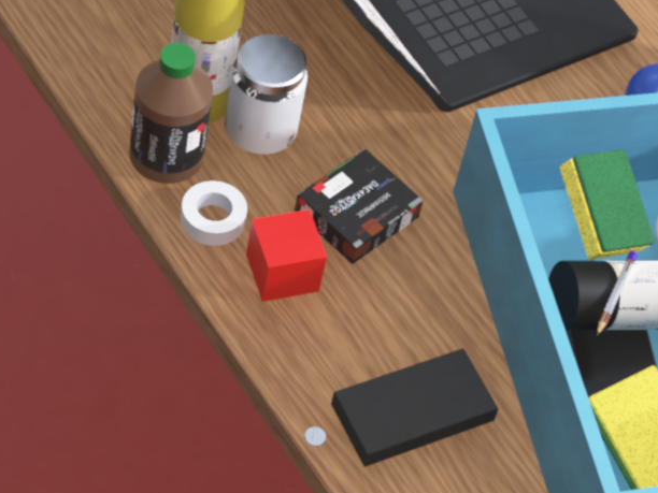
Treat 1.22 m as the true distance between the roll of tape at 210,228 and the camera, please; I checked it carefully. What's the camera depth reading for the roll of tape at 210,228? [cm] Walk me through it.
Depth = 122.0 cm (your figure)
There's nothing to calculate: the depth is 122.0 cm.
